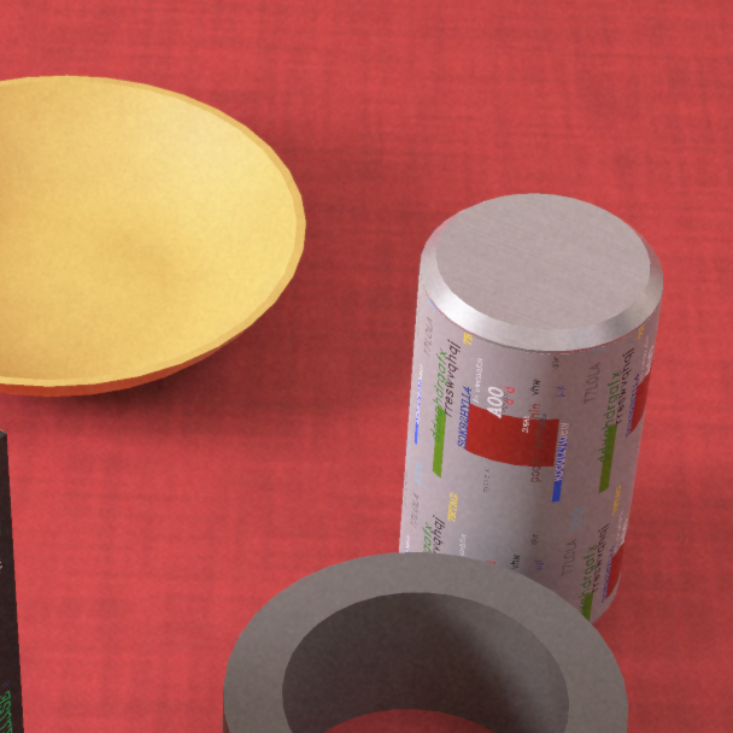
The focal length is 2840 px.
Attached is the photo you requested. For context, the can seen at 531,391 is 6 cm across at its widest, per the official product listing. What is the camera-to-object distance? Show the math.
Real size = 6.0 cm, as given
Edges: (411, 385), (643, 420)
Size in pixels = √((643 - 411)² + (420 - 385)²) = 235 px
Depth = focal length × real size / size in pixels = 2840 × 6.0 / 235 = 72.5 cm
